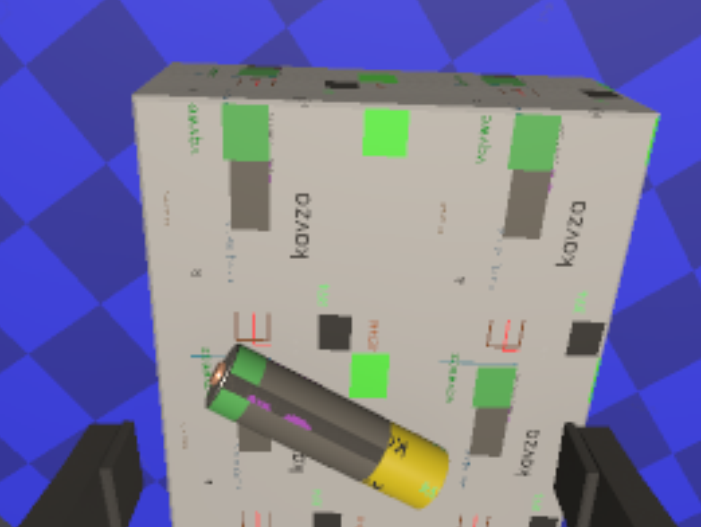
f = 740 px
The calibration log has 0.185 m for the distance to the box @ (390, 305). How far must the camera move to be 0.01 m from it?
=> 0.175 m
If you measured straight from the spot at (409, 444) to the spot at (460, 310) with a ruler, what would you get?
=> 0.037 m
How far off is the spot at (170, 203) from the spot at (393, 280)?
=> 0.056 m
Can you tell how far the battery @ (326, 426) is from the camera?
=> 0.178 m
